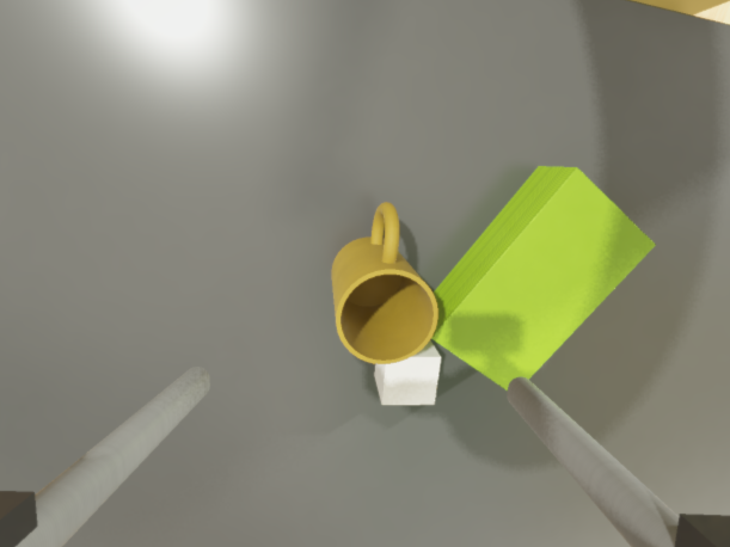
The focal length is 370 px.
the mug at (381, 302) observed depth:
13.7 inches.
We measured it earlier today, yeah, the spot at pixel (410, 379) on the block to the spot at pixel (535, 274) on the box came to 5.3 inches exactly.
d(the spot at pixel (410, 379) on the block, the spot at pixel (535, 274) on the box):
5.3 inches.
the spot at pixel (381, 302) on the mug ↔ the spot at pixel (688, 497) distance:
19.1 inches.
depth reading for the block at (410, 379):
12.7 inches.
